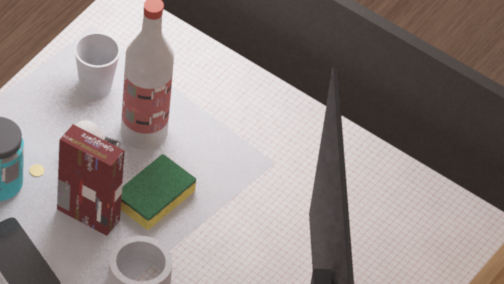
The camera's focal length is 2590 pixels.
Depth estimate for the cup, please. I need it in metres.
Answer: Approximately 4.21 meters
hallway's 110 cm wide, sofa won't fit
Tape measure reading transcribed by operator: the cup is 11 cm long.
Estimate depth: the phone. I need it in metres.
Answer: Approximately 4.12 meters
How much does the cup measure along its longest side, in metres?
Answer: 0.11 meters
